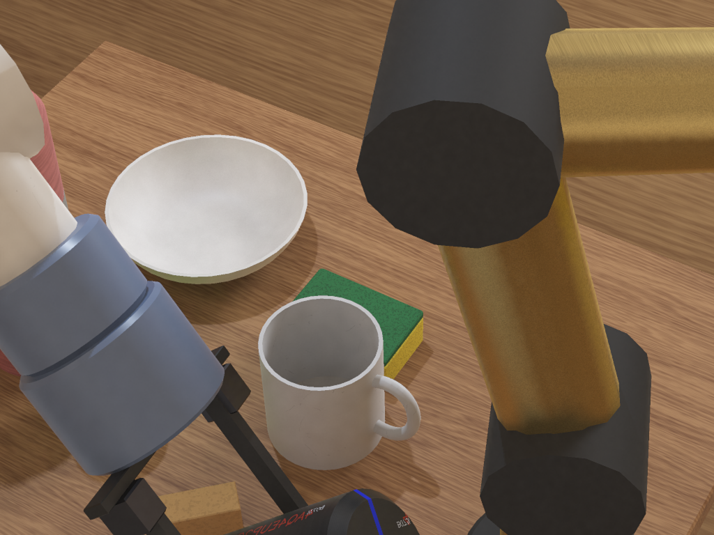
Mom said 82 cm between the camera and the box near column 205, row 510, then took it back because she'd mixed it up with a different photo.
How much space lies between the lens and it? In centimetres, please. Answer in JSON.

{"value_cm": 115.2}

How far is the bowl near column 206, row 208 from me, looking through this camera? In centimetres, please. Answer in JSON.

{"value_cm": 140.1}

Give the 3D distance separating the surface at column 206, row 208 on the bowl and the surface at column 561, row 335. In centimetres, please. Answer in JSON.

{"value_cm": 57.6}

